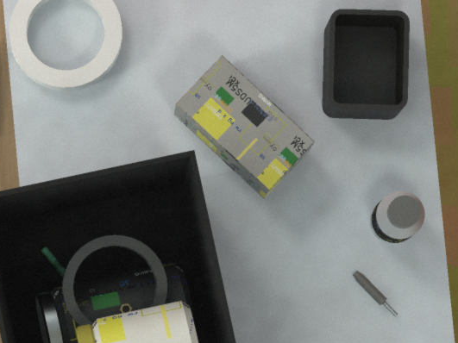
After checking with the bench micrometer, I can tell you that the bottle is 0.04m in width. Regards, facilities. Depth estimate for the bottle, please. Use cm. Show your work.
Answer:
True size = 4.0 cm (given)
Endpoints: (380, 201), (413, 234)
Size in pixels = sqrt((413 - 380)^2 + (234 - 201)^2) = 47 px
Focal length: about 2390 px
Distance from the camera = focal length * true size / size in pixels = 2390 * 4.0 / 47 = 203.4 cm
